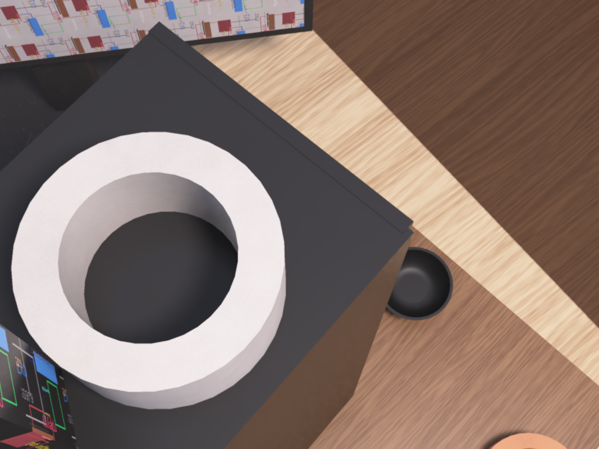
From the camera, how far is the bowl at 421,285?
roughly 0.927m

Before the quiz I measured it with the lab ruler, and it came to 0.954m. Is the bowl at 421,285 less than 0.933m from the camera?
nope

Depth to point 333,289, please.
roughly 0.426m

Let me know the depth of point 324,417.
roughly 0.79m

